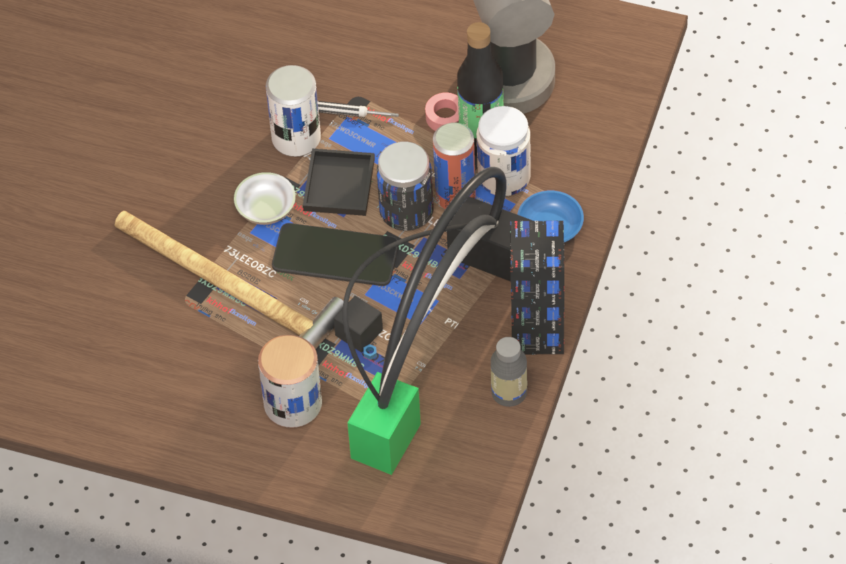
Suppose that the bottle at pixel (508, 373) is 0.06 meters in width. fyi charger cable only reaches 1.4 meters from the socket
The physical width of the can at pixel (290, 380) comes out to 0.1 meters.
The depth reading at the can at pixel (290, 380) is 5.74 meters.
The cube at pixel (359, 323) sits 5.91 meters from the camera.
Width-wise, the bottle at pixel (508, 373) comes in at 0.06 meters.
